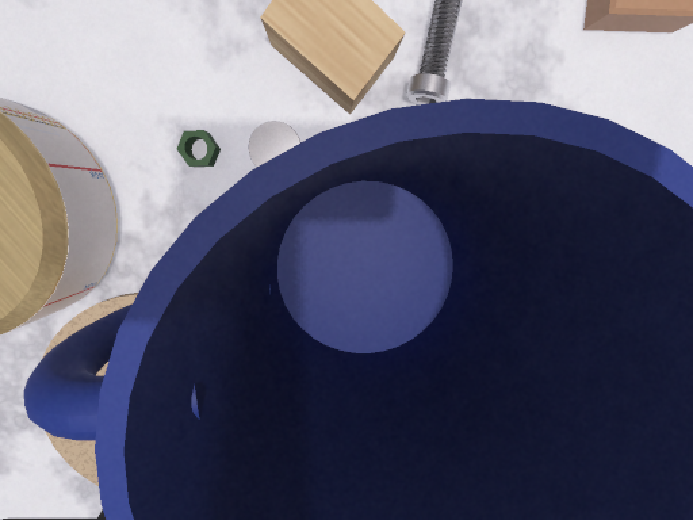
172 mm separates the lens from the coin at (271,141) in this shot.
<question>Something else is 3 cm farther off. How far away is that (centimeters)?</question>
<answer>20.2 cm</answer>
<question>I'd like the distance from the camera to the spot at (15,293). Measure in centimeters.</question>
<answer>13.8 cm</answer>
